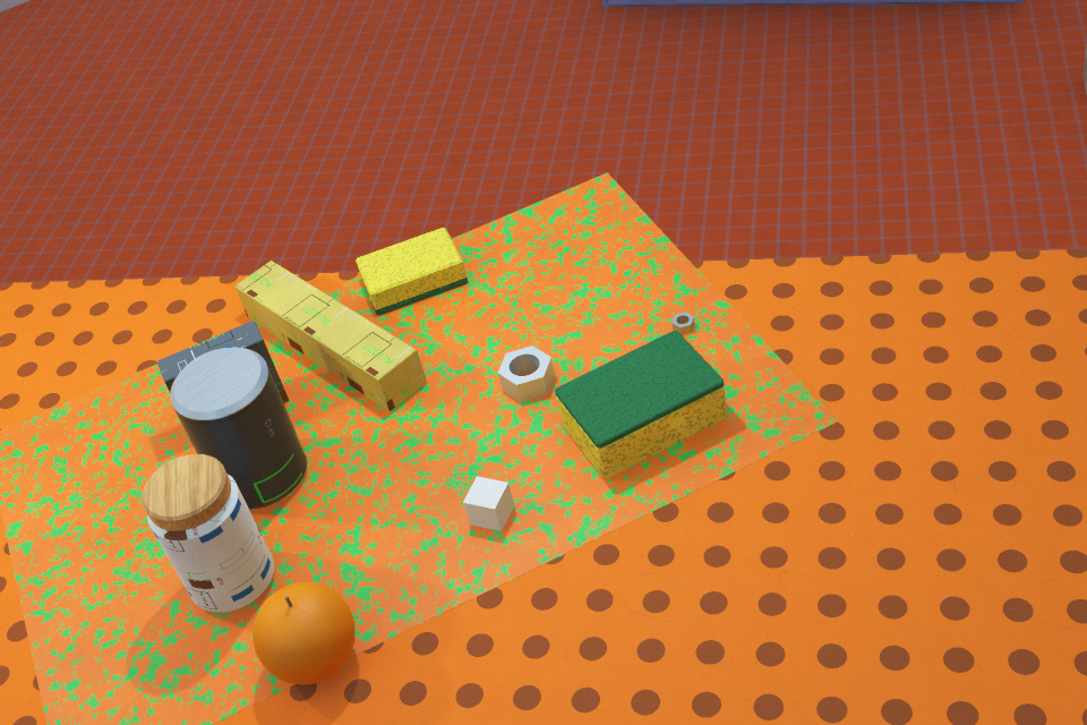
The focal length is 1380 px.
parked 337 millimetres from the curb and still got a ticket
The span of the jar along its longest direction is 118 millimetres.
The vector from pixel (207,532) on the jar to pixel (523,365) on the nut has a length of 301 millimetres.
